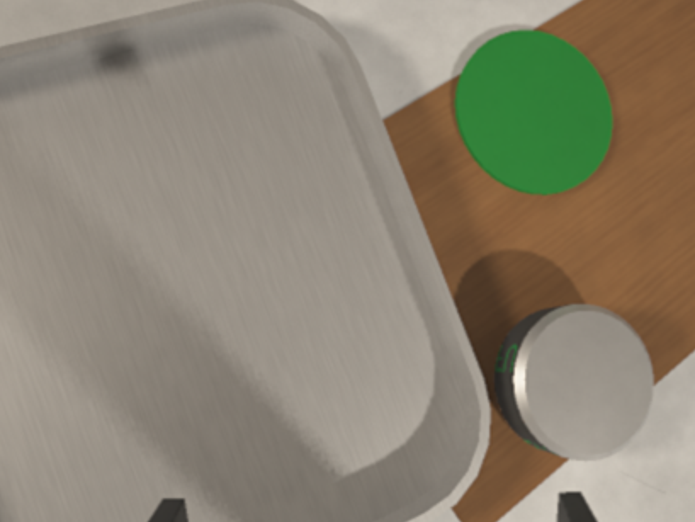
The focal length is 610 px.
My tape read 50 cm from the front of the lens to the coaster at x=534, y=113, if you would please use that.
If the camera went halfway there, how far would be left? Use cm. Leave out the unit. 25
